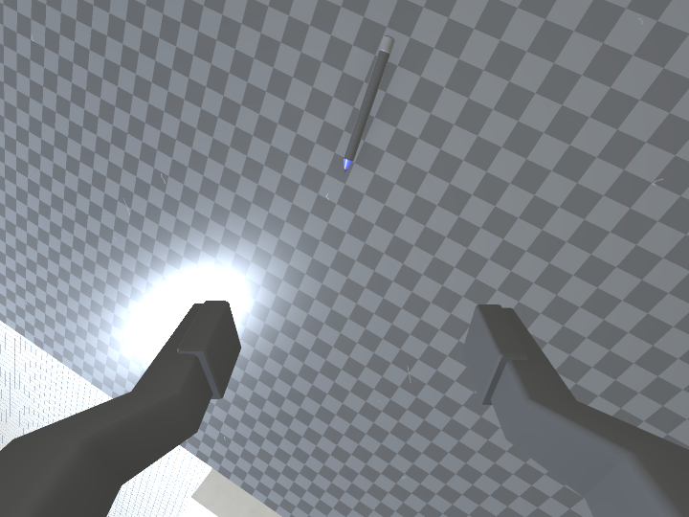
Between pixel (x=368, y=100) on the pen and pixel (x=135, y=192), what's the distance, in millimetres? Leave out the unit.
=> 301
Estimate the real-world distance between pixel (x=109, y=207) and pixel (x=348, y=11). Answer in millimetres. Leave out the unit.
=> 359
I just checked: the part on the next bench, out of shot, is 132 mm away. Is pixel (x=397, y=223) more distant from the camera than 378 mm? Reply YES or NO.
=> NO
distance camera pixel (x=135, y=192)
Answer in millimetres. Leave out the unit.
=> 383
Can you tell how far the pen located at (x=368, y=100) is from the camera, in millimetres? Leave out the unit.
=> 268
